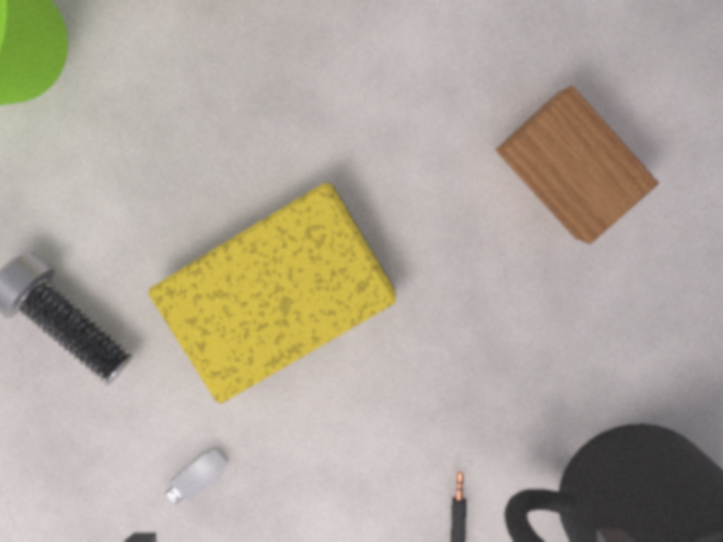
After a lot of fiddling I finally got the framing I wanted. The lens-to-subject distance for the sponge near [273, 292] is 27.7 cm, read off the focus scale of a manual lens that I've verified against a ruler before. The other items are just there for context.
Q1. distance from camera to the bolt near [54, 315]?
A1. 28.3 cm

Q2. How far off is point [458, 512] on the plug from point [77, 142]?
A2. 20 cm

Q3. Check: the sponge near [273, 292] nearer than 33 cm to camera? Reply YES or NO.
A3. YES

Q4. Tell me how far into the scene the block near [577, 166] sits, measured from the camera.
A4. 26.4 cm

